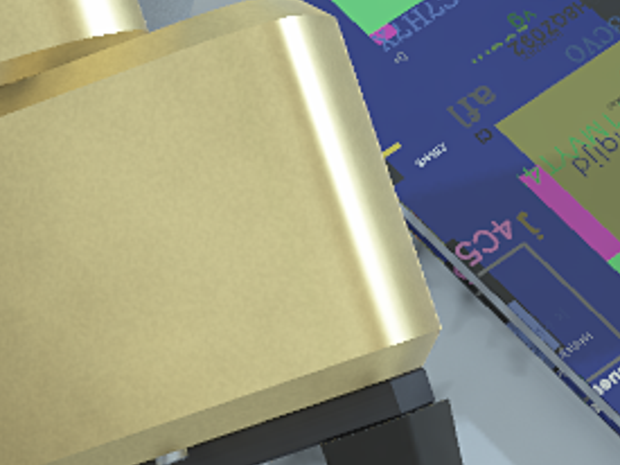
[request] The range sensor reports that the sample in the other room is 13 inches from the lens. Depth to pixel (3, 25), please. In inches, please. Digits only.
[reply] 21
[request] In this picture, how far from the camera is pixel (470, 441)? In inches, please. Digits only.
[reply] 37
